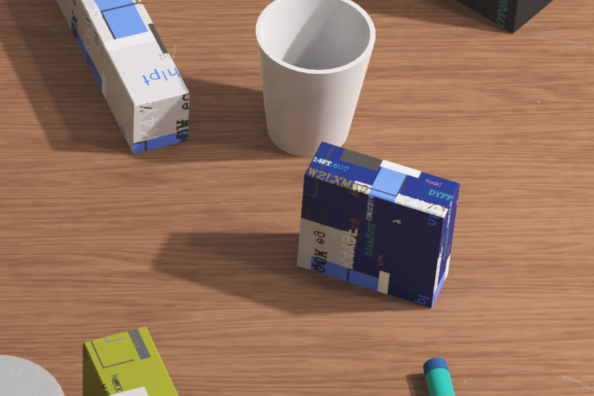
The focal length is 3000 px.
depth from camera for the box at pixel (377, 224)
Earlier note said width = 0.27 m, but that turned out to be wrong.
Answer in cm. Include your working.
True size ≈ 9.1 cm
Opposite edges: (302, 202), (450, 247)
Size in the image = √((450 − 302)² + (247 − 202)²) = 155 px
Distance from the camera = focal length × true size / size in the image = 3000 × 9.1 / 155 = 176.1 cm
